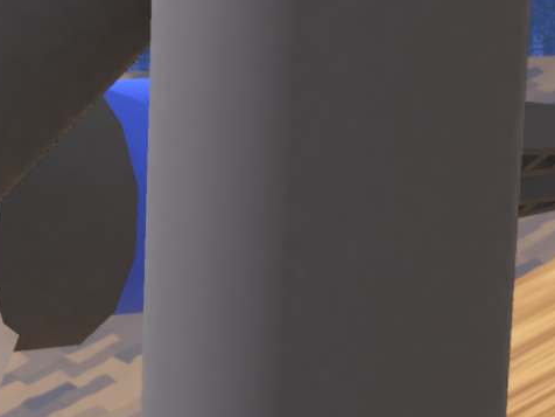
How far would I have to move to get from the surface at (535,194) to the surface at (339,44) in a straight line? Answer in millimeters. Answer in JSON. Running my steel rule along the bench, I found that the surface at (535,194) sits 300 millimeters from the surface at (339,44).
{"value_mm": 300}
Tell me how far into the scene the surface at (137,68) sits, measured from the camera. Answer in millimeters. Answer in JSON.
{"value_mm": 3453}
